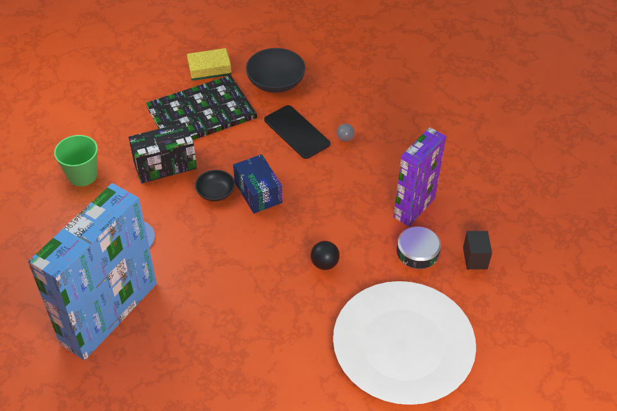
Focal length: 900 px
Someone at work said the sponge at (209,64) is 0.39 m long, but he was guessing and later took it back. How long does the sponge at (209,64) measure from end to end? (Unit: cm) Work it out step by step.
Depth ~ 209.5 cm
Opposite edges: (189, 67), (229, 61)
Size in the image = sqrt((229 - 189)**2 + (67 - 61)**2) = 40 px
True size = depth * size in the image / focal length = 209.5 * 40 / 900 = 9.3 cm
